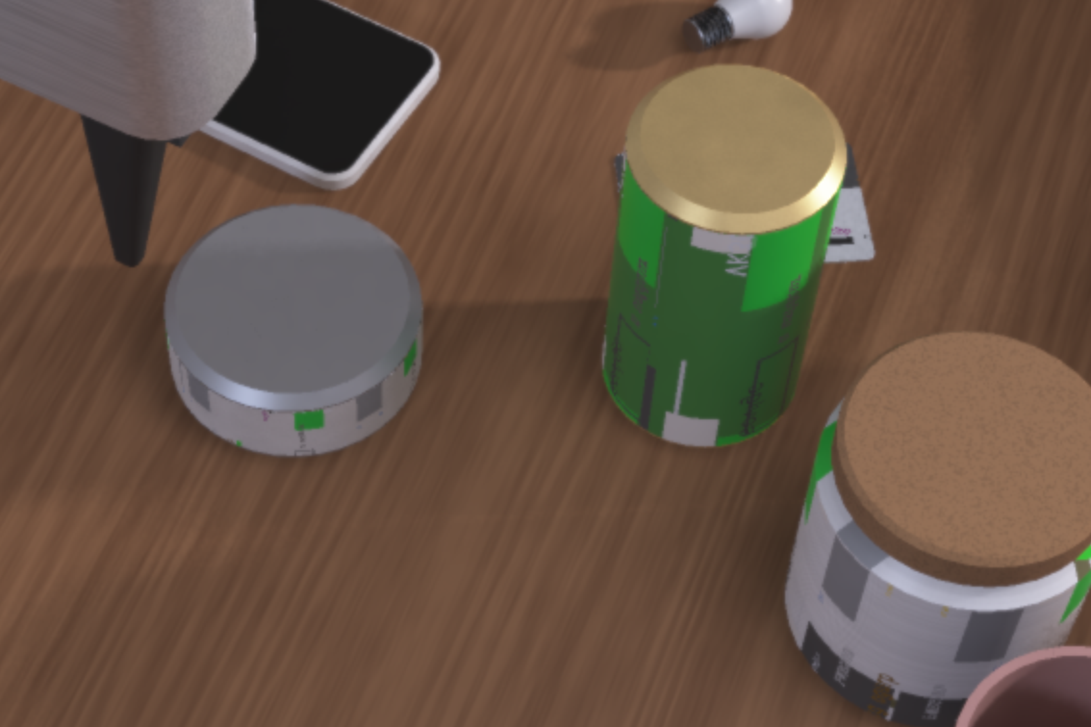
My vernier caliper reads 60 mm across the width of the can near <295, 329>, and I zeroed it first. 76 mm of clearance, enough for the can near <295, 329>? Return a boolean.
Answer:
True
